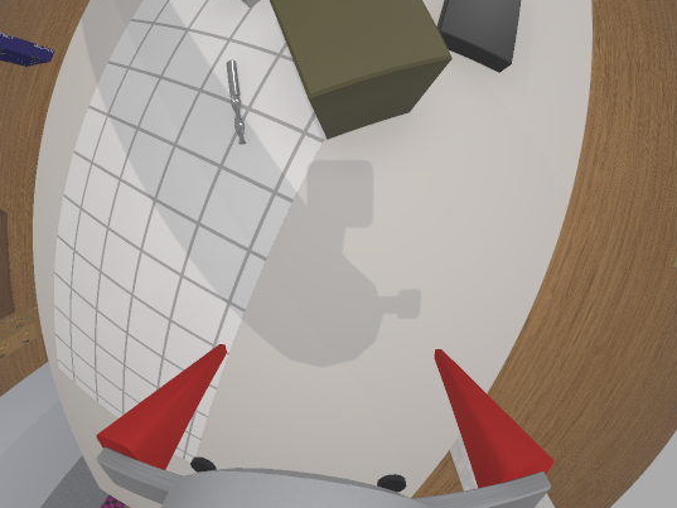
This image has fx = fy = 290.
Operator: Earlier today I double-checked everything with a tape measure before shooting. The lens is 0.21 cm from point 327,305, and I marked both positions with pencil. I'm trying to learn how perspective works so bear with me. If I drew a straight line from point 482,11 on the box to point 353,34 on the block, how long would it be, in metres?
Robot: roughly 0.14 m
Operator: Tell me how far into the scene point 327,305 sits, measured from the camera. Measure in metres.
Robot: It looks closer to 0.21 m, so I'd double-check that 0.21 cm.
